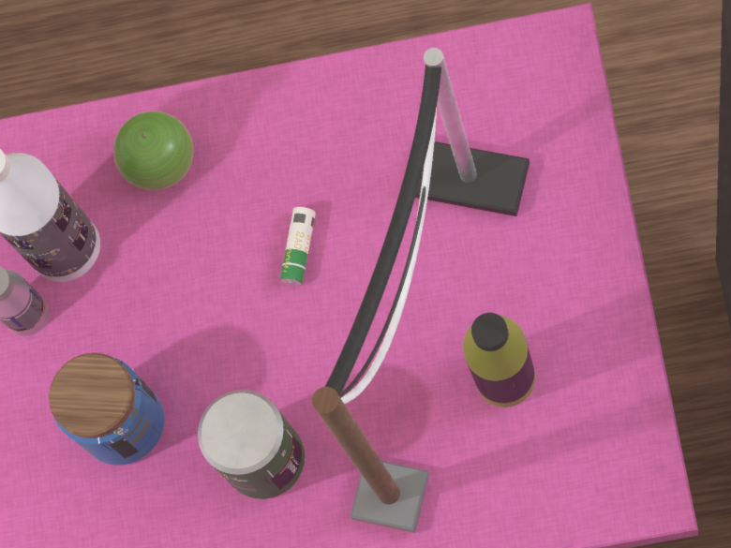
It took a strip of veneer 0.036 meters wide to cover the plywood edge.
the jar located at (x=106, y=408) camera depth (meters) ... 1.8
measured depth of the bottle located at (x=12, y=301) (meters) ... 1.9
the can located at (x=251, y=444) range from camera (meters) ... 1.7
